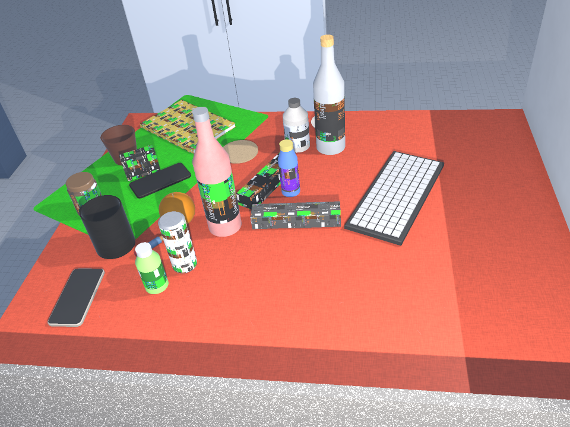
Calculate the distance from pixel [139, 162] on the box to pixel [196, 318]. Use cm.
50.5
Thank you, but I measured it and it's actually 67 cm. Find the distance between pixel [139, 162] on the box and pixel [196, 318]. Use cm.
67
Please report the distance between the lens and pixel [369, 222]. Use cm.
155.5
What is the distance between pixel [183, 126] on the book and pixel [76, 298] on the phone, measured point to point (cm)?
83.4
